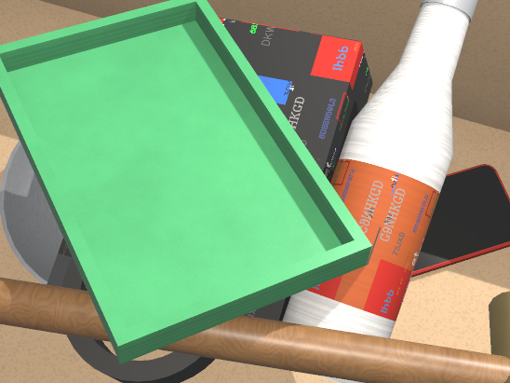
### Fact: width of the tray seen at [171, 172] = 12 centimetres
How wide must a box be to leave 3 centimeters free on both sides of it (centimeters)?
That would be 18 centimeters.

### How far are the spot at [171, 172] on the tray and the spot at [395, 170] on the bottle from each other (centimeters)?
10.6 centimeters

